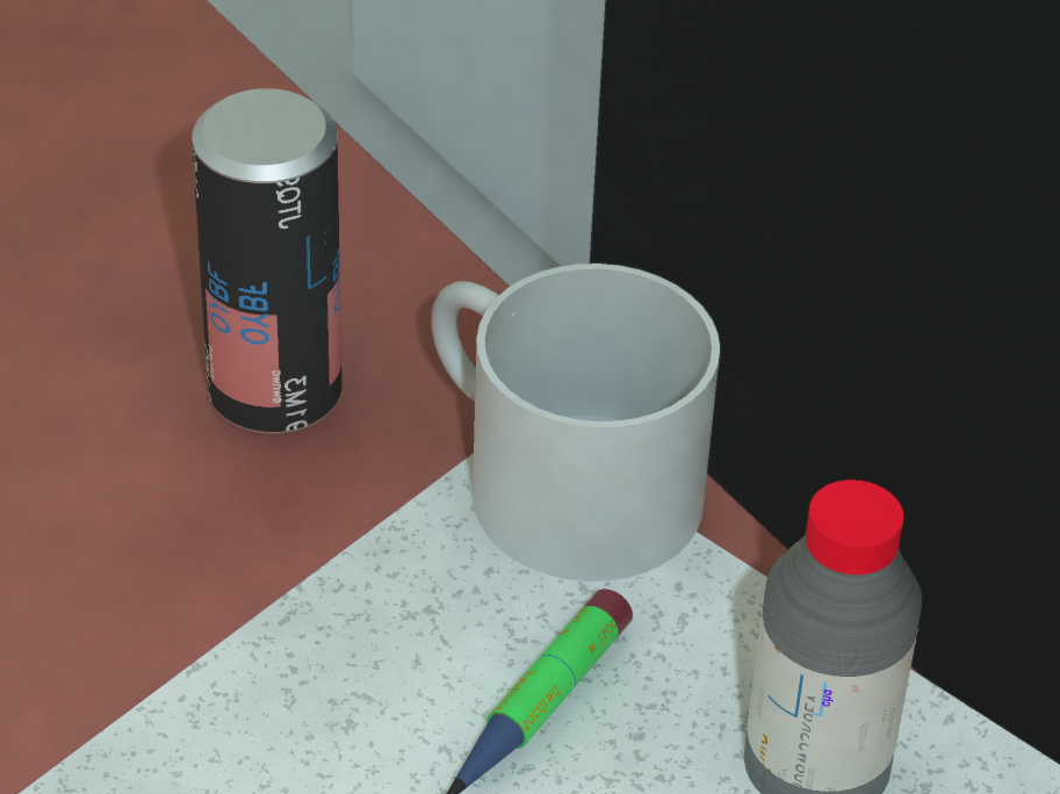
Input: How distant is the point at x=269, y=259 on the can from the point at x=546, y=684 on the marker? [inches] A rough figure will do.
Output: 7
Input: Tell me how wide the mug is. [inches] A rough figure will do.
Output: 4
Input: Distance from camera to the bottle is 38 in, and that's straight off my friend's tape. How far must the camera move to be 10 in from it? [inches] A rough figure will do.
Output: 28
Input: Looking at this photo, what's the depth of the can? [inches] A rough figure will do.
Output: 43
